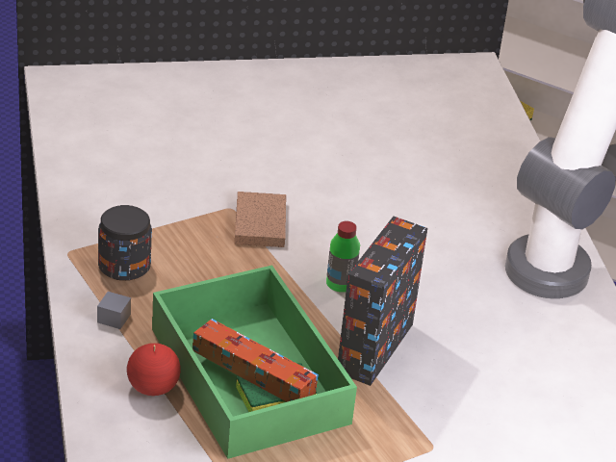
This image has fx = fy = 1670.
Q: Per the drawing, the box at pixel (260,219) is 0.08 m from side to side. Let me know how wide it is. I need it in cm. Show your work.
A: Physical size = 8.0 cm (from the question)
There's nothing to calculate: the width is 8.0 cm.
